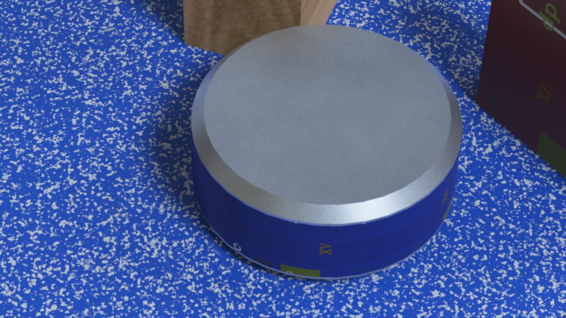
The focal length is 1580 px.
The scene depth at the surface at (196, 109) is 19.4in.
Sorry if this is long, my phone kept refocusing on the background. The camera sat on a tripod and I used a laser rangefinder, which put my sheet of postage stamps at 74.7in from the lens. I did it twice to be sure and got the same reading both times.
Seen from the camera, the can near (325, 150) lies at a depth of 18.8in.
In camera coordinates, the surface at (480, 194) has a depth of 20.2in.
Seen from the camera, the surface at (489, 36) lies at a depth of 20.3in.
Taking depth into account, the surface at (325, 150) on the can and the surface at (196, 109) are 1.7in apart.
